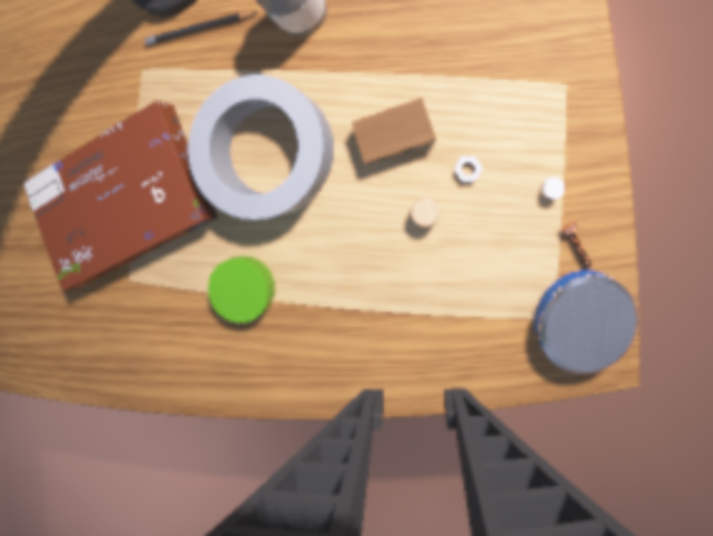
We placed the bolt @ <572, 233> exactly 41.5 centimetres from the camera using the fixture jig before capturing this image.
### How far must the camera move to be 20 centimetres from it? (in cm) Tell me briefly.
That would be 21.5 centimetres.

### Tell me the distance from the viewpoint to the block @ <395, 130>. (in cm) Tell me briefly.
The camera is 40.5 centimetres from the block @ <395, 130>.

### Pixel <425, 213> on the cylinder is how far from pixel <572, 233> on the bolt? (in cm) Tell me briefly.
Straight line: 12.5 centimetres.

